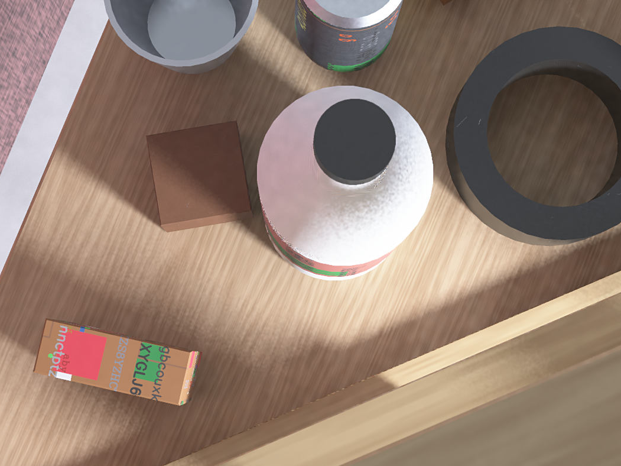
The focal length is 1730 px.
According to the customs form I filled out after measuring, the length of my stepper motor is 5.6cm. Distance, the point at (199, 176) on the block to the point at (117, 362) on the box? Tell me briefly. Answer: Close to 11.2cm.
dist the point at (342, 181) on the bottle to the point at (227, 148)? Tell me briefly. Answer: Somewhere around 25.5cm.
